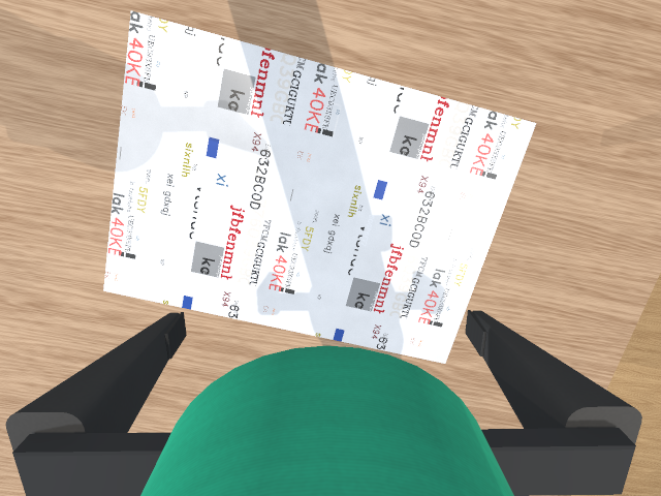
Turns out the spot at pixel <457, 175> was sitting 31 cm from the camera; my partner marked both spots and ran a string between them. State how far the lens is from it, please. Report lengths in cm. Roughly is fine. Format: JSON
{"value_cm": 31}
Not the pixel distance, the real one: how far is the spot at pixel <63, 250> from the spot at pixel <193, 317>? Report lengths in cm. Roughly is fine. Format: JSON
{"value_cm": 12}
